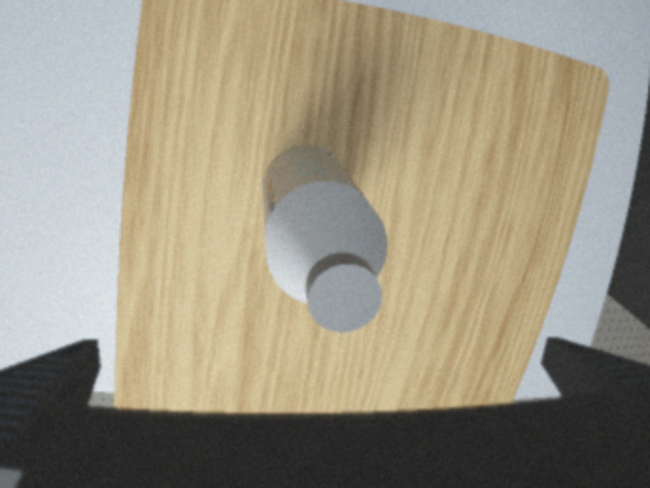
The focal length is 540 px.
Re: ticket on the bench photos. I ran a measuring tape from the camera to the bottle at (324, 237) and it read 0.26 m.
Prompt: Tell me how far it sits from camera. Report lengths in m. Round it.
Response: 0.26 m

